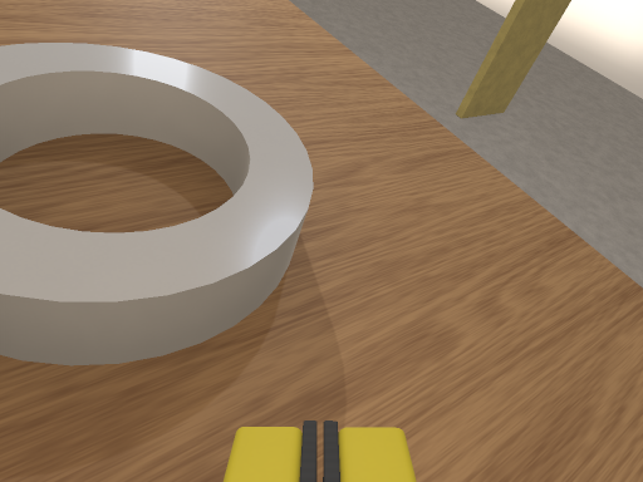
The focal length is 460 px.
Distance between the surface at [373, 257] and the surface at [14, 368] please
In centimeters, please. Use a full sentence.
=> A straight line from the surface at [373, 257] to the surface at [14, 368] would be 11 centimetres long.
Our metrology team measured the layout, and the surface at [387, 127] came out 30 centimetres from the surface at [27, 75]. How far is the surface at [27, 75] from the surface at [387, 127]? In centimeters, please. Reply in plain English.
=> Straight-line distance, the surface at [27, 75] to the surface at [387, 127]: 30 centimetres.
